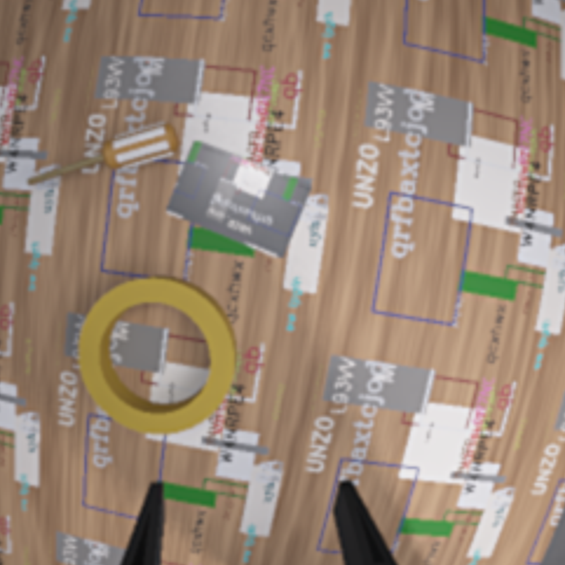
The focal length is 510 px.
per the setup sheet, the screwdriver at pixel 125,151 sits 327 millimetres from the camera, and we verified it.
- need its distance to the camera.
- 327 millimetres.
